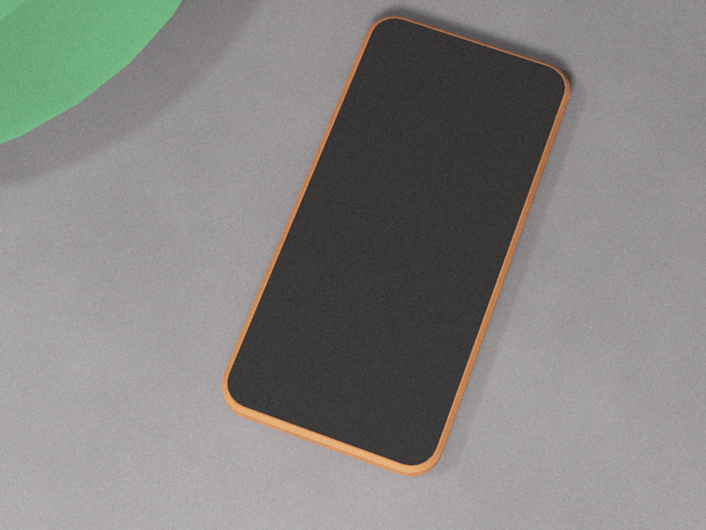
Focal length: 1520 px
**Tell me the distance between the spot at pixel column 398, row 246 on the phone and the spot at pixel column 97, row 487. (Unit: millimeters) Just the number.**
127

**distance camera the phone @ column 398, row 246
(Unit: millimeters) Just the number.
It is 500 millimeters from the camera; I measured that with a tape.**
500

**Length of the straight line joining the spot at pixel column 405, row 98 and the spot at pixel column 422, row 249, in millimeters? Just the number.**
56

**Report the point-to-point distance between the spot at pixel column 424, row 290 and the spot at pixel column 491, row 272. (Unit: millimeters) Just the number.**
23

